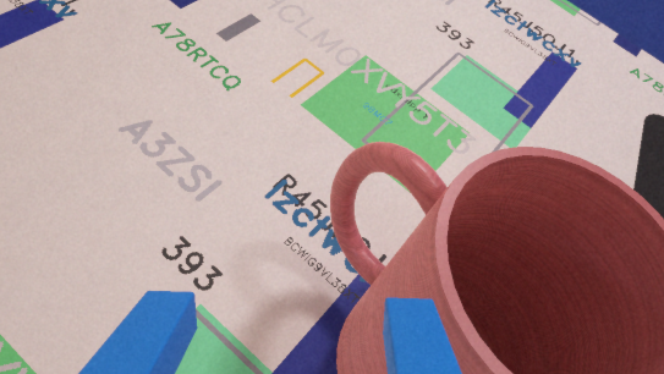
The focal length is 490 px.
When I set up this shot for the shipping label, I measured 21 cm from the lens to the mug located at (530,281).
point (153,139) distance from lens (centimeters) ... 27.9
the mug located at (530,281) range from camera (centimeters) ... 21
